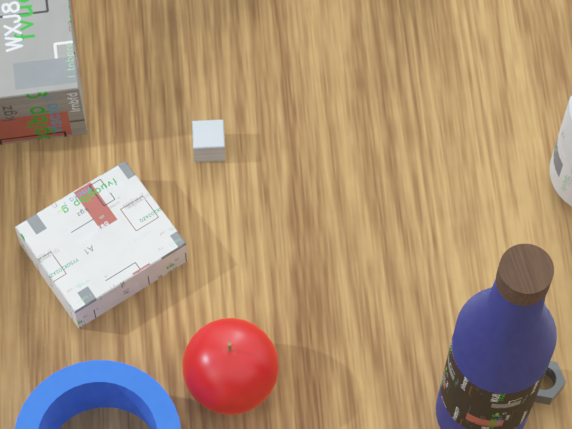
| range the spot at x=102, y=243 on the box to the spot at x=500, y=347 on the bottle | 30.7 centimetres. |
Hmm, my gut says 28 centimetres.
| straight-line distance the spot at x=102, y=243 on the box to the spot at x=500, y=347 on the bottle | 30.7 centimetres. |
